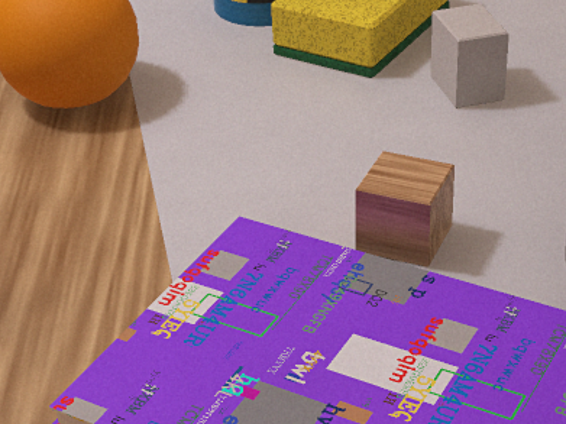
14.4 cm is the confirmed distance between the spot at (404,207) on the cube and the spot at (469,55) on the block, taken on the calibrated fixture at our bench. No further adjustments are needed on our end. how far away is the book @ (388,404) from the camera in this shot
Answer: The camera is 48 cm from the book @ (388,404).
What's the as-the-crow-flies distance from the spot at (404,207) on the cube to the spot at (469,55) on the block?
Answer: You said it's 14.4 cm.
